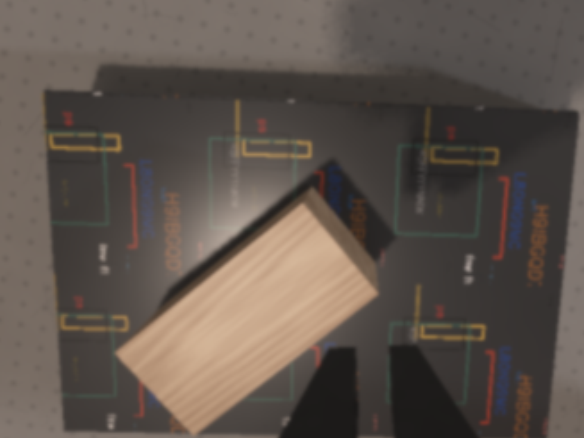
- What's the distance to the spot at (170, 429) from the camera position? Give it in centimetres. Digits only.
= 20.8
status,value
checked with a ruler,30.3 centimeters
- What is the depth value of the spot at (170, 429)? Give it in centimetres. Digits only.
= 30.3
